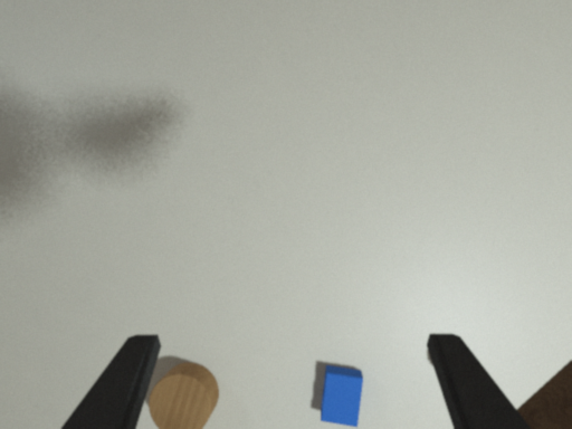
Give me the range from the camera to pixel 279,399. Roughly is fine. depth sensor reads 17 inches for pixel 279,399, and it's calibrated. The stated value is 17 inches.
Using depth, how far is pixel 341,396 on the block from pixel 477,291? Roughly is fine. Straight line: 7 inches.
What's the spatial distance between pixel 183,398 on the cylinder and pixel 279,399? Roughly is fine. I get 4 inches.
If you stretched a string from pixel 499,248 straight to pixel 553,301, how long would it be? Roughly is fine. 3 inches
